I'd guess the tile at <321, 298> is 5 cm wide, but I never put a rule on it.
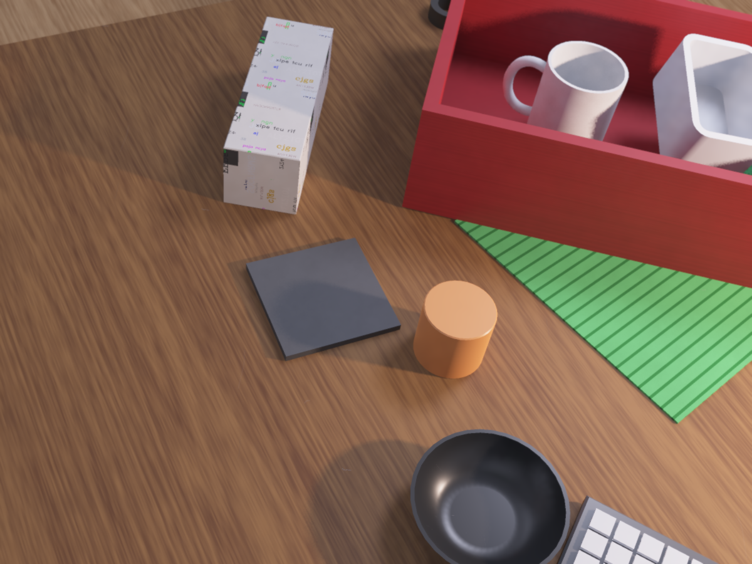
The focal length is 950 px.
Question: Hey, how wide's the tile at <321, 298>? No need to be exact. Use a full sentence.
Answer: The width of the tile at <321, 298> is 10 cm.

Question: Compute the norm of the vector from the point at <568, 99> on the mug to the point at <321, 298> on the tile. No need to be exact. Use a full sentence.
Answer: As the crow flies, the point at <568, 99> on the mug to the point at <321, 298> on the tile is 31 cm.

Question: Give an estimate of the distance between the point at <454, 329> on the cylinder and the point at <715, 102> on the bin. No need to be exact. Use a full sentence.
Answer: The segment joining the point at <454, 329> on the cylinder and the point at <715, 102> on the bin has a length of 41 cm.

